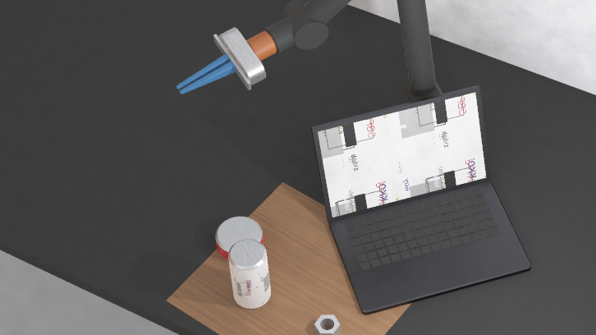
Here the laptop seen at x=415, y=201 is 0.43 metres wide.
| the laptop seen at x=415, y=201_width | 0.43 metres. |
